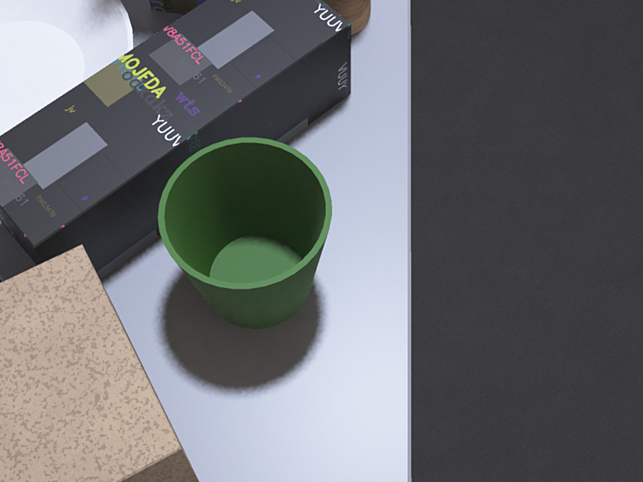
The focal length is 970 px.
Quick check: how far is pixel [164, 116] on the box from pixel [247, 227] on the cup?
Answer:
7.7 cm.
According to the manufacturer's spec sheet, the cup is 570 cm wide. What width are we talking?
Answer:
570 cm can't be right. It looks like about 8.1 cm.
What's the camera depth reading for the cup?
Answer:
53.3 cm.
